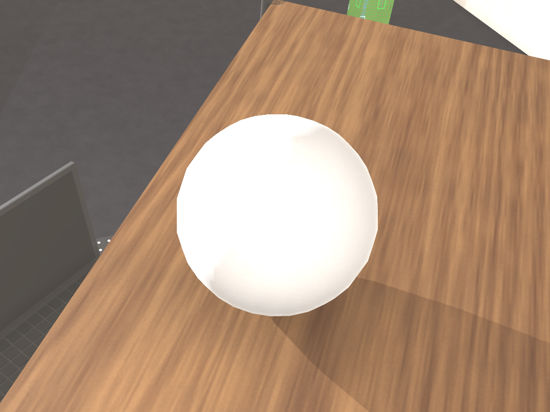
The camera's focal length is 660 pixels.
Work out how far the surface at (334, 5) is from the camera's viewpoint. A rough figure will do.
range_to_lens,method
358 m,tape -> I think there's been a mix-up: it looks like 358 centimetres, not 358 m.
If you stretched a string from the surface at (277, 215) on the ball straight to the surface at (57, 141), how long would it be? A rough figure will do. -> That's roughly 252 centimetres.
